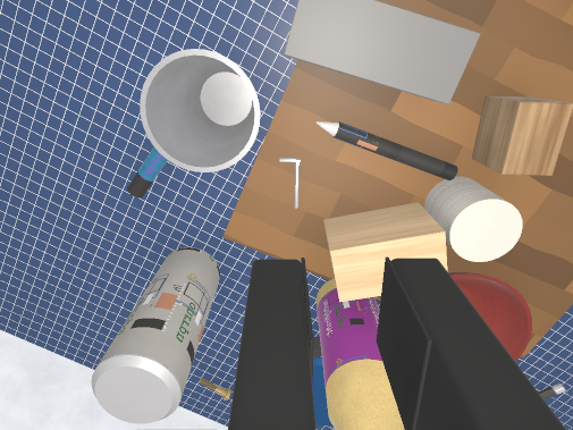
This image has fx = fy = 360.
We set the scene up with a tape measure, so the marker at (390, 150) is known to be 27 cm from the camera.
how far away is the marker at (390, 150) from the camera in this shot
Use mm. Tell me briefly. Seen from the camera, the marker at (390, 150) lies at a depth of 270 mm.
